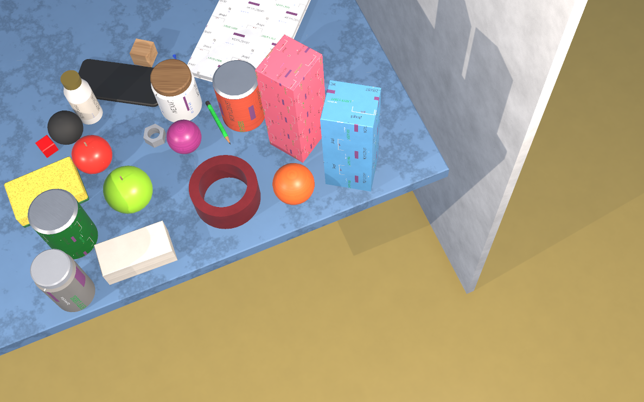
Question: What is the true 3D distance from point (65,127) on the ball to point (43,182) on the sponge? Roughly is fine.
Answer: 0.1 m

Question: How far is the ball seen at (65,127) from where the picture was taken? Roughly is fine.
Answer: 1.3 m

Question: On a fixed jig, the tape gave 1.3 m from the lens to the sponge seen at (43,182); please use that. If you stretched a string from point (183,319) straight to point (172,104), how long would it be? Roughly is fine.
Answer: 0.8 m

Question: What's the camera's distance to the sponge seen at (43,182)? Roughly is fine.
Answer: 1.3 m

